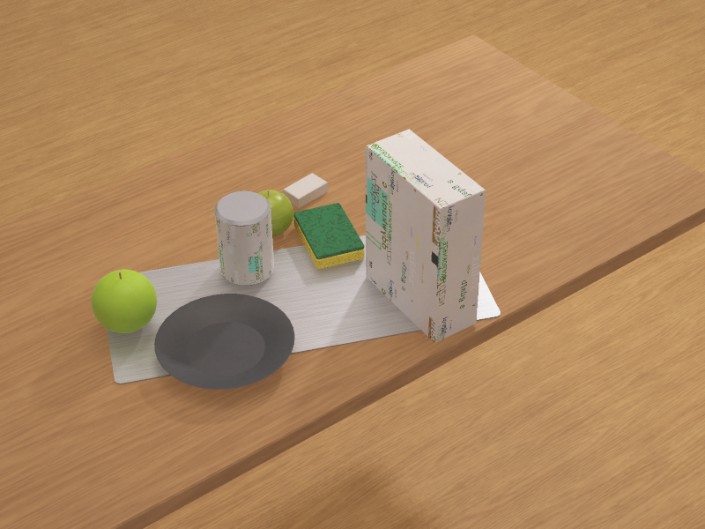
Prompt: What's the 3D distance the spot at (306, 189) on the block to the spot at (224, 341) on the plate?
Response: approx 0.32 metres

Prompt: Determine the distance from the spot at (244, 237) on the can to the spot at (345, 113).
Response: About 0.46 metres apart.

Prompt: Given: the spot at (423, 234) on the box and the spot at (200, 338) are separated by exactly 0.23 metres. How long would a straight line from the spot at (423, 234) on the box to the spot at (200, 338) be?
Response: Straight line: 0.23 metres.

